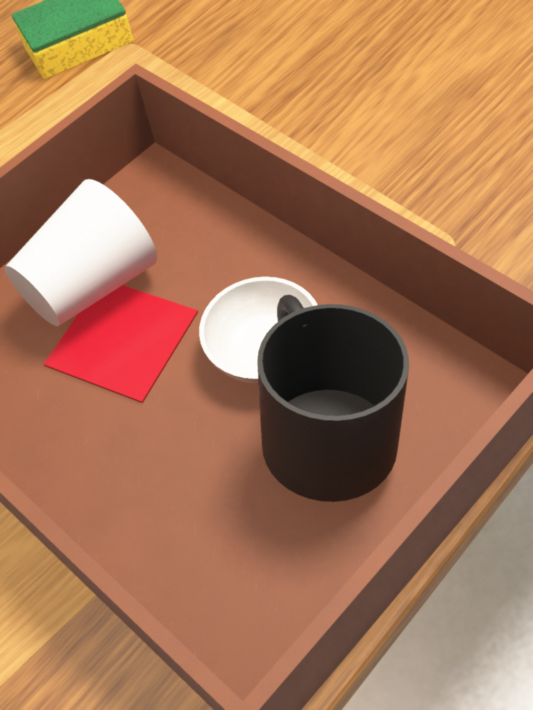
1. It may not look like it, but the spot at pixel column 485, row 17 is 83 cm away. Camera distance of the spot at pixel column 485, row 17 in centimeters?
83 cm.
